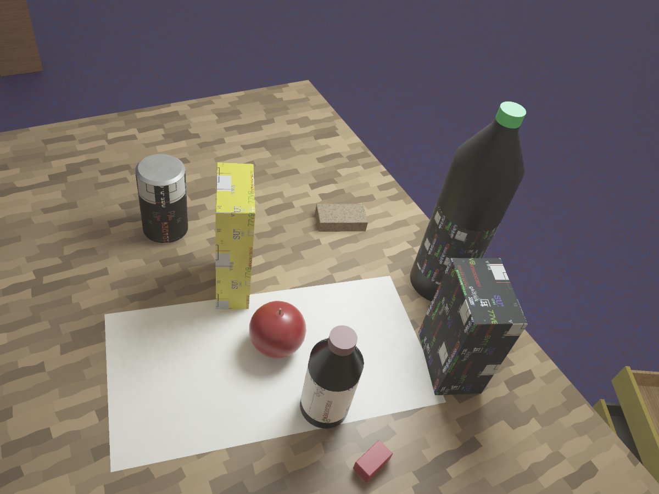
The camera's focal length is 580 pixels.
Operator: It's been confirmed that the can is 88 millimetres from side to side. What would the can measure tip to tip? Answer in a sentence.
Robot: Along its longest axis, the can measures 180 millimetres.
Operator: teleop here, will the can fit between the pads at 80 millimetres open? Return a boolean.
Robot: false
